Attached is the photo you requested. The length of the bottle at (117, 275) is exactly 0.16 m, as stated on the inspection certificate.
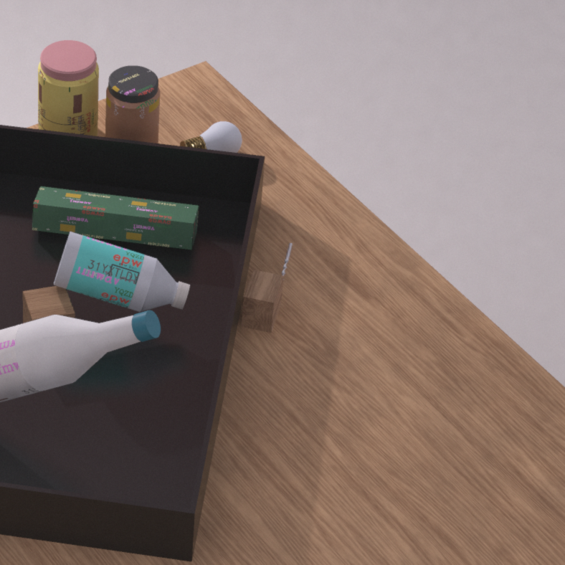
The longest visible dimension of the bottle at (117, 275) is 0.16 m.
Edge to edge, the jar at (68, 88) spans 0.08 m.
